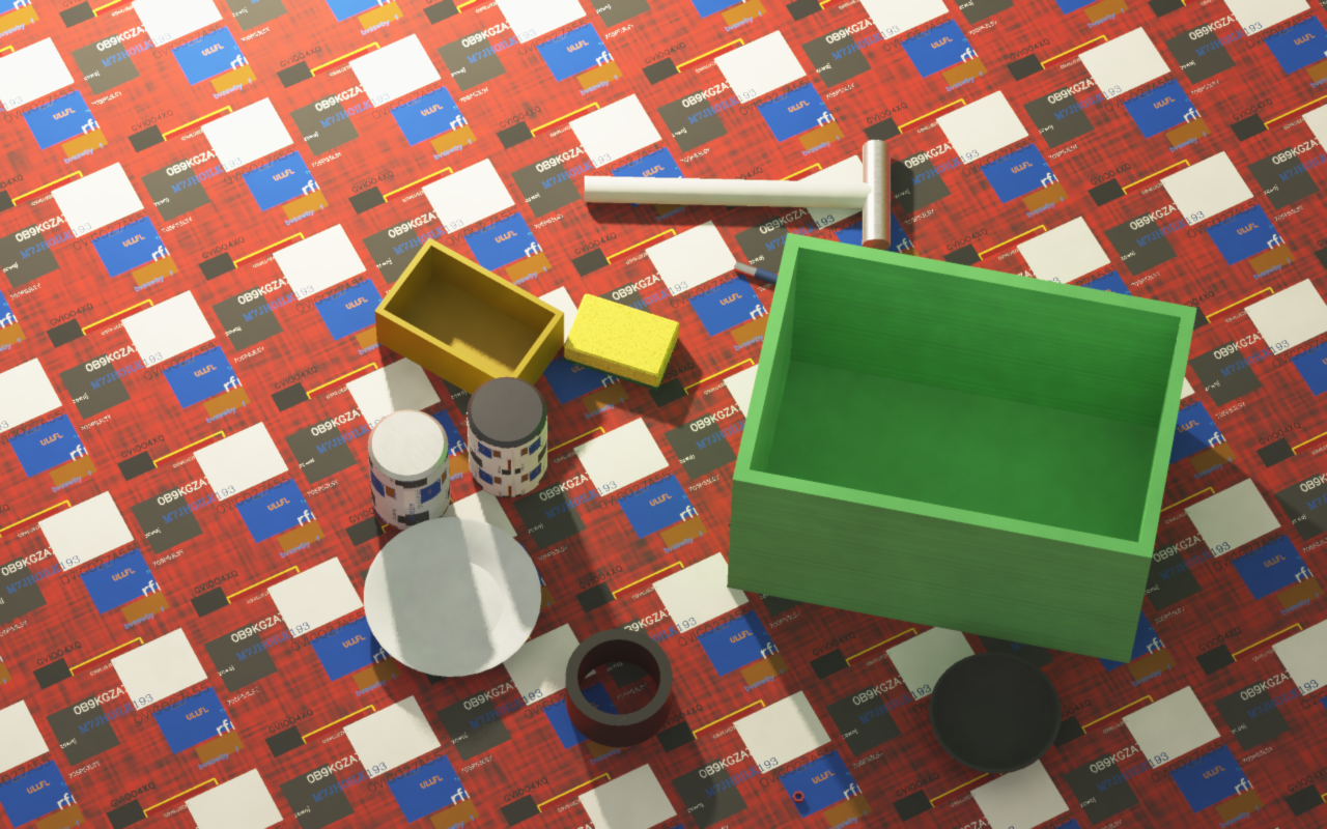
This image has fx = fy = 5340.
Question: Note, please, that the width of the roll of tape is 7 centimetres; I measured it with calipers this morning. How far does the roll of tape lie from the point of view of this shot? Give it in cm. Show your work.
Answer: Physical size = 7.0 cm, as given
Edges: (565, 688), (671, 688)
Apparent size = 671 - 565 = 106 px
Depth = focal length * physical size / apparent size = 5340 * 7.0 / 106 = 352.6 cm
